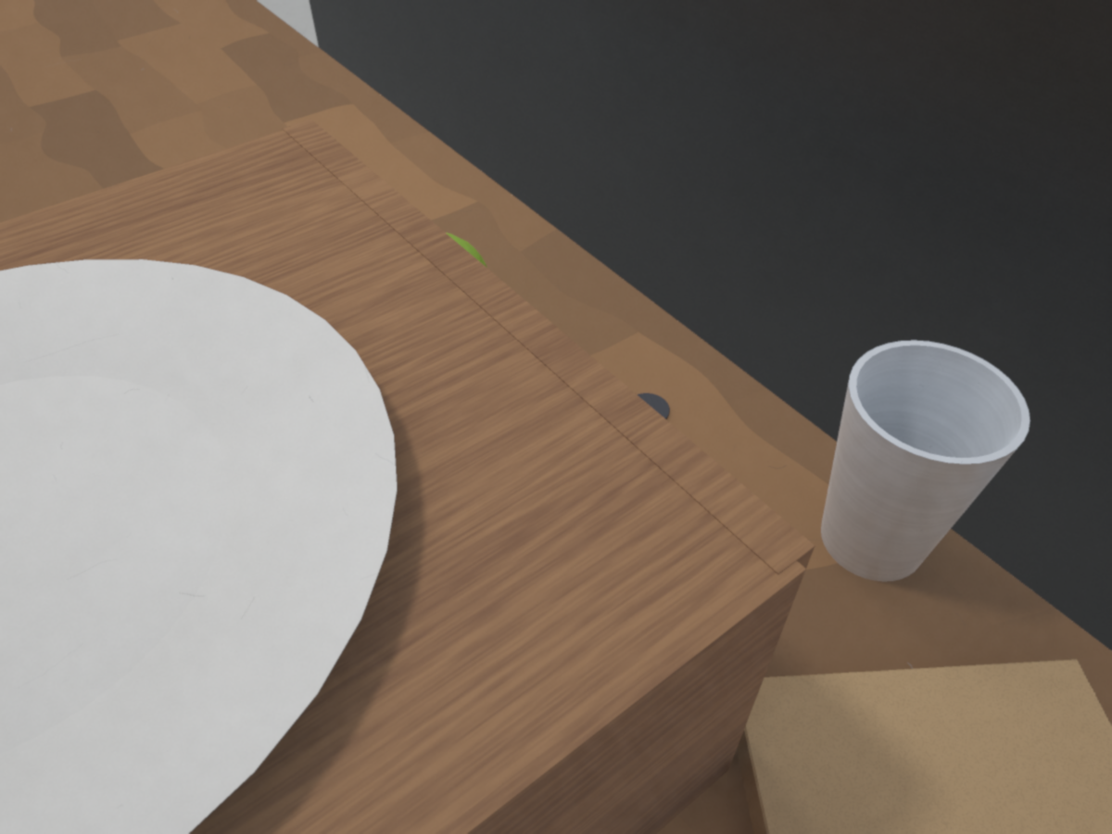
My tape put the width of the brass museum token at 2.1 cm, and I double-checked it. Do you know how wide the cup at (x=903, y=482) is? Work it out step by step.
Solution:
Distance ~ 35.4 cm
Endpoints: (844, 405), (967, 507)
Size in the image = sqrt((967 - 844)**2 + (507 - 405)**2) = 160 px
Focal length ~ 840 px
Physical size = distance * size in the image / focal length = 35.4 * 160 / 840 = 6.7 cm
